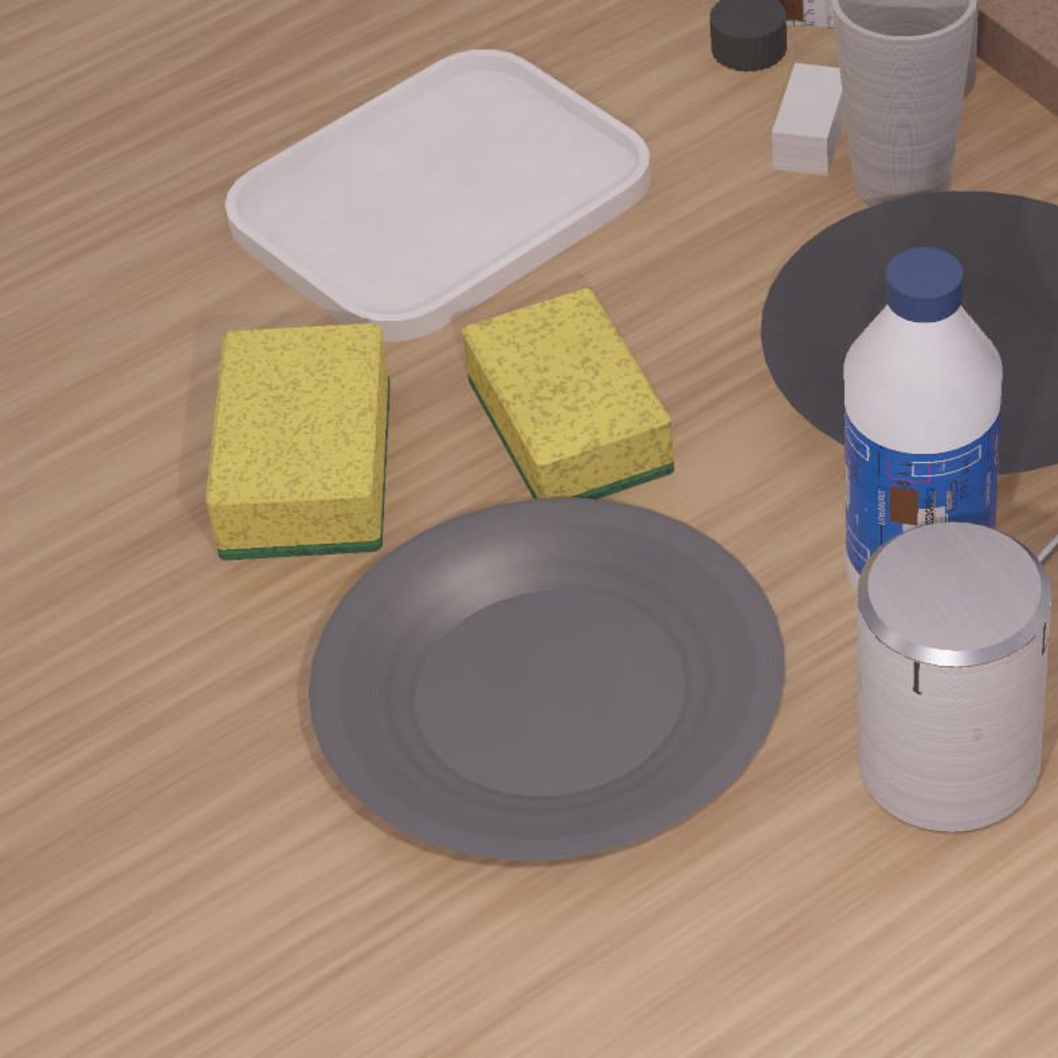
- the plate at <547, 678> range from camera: 121 cm.
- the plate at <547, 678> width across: 20 cm.
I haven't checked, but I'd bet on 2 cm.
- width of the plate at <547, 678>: 20 cm.
